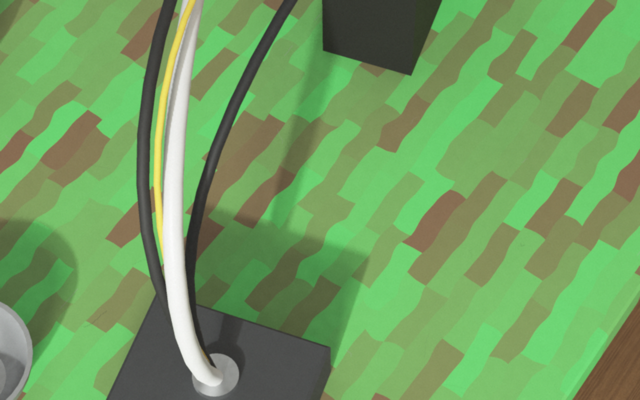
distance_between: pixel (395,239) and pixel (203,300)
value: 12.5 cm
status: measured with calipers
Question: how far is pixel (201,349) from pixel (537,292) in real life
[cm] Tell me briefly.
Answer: Straight line: 23.3 cm.

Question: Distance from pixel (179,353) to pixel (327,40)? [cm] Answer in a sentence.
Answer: I get 25.5 cm.

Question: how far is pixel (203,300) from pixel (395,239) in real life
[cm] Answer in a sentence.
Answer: The answer is 12.5 cm.

